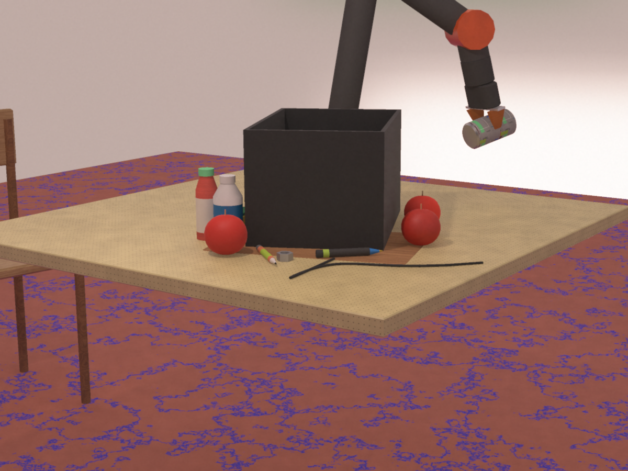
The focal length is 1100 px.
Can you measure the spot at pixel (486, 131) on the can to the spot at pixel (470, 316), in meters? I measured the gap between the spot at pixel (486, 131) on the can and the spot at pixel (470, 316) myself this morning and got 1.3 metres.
1.3

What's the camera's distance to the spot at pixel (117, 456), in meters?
2.34

